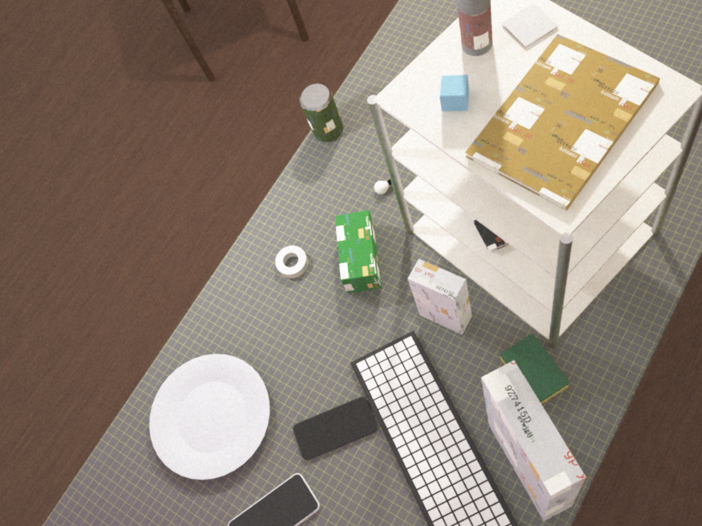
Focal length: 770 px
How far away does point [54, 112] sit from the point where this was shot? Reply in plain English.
Somewhere near 295.5 cm.
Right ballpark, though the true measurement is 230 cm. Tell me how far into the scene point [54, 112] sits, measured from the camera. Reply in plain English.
230 cm from the camera.
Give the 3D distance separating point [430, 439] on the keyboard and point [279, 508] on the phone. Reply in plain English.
I get 22.3 cm.
